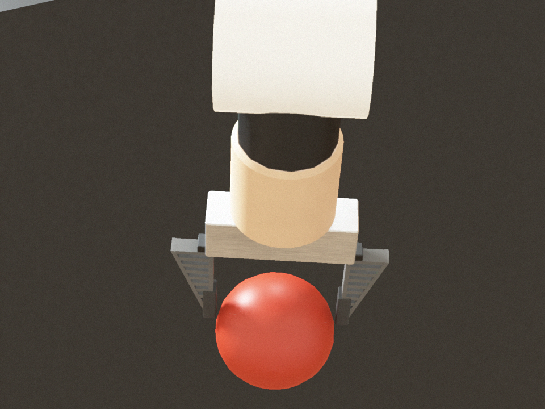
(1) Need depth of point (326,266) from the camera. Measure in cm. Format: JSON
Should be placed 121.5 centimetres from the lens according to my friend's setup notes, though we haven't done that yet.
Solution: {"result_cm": 147.9}
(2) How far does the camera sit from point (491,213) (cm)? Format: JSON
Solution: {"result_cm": 152.4}
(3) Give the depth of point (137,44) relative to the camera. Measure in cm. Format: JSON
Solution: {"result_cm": 112.3}
